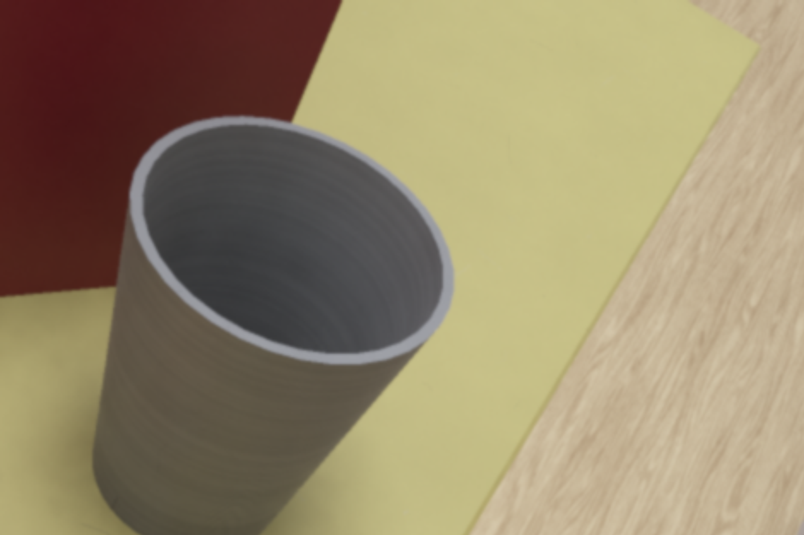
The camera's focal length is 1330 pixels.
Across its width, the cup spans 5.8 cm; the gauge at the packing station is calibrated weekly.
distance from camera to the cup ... 29.3 cm
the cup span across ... 5.8 cm
